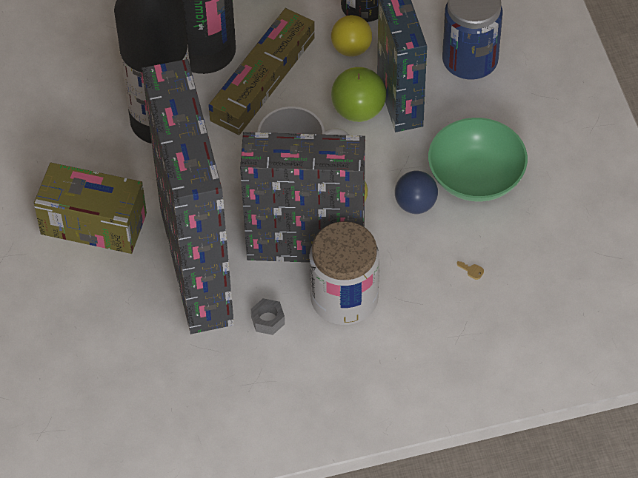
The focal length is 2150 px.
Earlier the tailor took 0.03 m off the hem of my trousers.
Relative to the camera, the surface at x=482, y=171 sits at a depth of 2.85 m.
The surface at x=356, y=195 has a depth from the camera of 2.64 m.
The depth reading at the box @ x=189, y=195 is 2.47 m.
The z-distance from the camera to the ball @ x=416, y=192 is 2.77 m.
